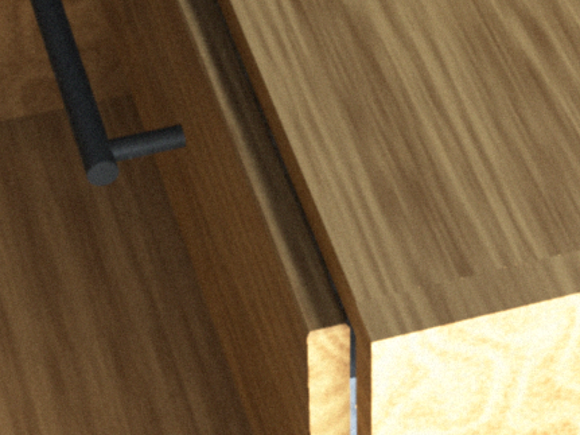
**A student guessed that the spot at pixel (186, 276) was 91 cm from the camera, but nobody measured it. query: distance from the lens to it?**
about 100.7 cm

